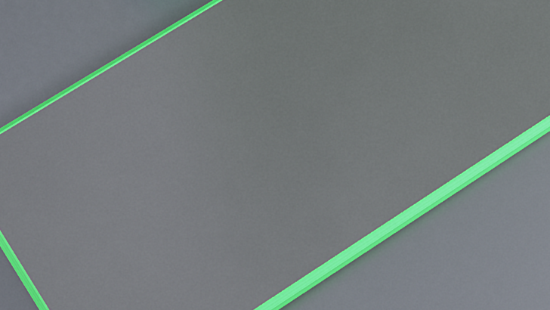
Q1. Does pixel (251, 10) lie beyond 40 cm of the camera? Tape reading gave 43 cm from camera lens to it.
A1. yes

